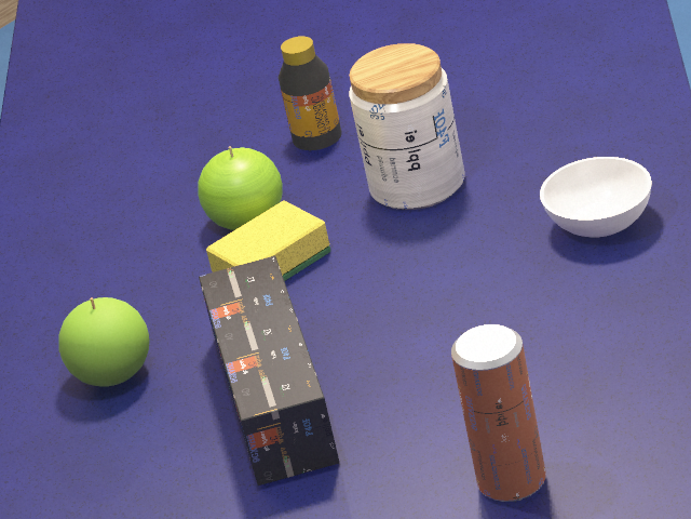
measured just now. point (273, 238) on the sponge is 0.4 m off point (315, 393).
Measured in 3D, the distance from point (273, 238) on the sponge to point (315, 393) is 0.4 m.
